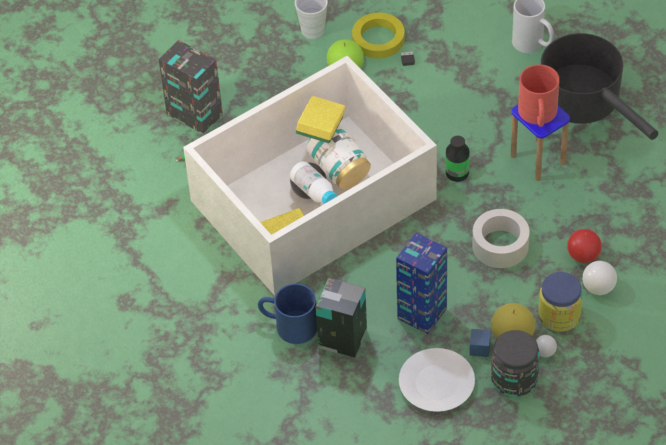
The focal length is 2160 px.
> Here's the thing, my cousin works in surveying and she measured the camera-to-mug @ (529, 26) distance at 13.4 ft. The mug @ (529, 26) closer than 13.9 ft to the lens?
yes
